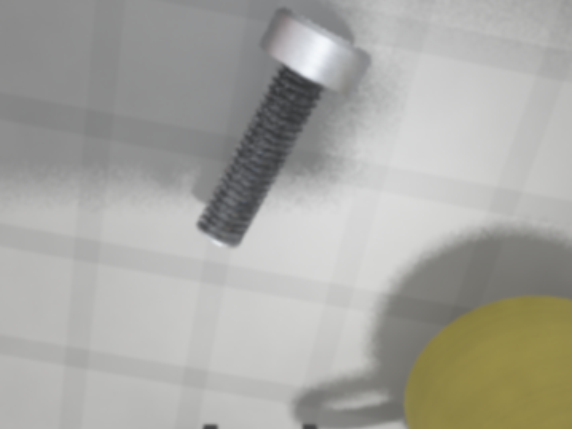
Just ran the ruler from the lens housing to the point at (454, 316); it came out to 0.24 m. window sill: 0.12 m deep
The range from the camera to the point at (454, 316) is 0.24 m.
